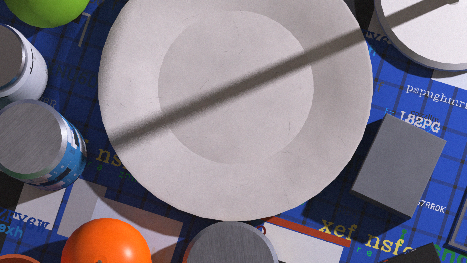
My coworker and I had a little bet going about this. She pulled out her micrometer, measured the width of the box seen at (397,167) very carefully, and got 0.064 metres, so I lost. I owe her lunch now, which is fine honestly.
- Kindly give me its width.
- 0.064 metres
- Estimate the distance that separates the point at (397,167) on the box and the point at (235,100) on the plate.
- About 0.174 metres
